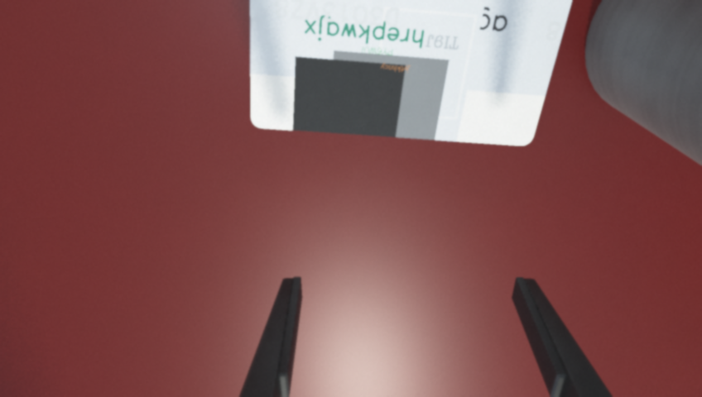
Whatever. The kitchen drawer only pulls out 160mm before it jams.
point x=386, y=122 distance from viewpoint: 151mm
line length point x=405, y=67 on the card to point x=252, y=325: 109mm
